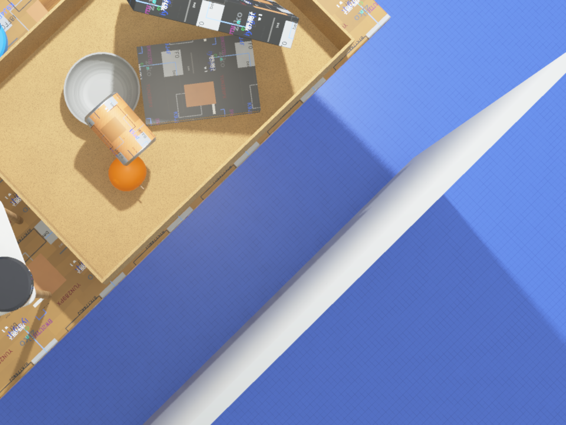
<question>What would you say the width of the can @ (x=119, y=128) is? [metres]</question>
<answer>0.07</answer>
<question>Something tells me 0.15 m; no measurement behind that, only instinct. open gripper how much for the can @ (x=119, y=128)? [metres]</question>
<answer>0.07</answer>
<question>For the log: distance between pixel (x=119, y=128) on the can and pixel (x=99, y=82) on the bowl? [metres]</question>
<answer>0.17</answer>
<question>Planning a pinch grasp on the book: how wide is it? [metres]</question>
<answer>0.14</answer>
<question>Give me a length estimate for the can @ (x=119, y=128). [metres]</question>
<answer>0.11</answer>
